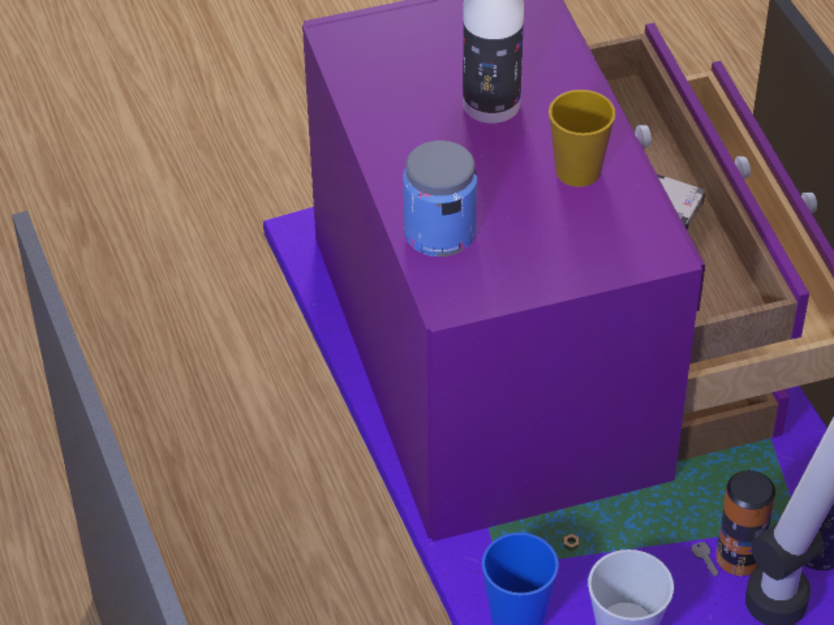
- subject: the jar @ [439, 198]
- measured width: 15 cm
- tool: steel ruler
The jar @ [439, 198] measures 15 cm across.
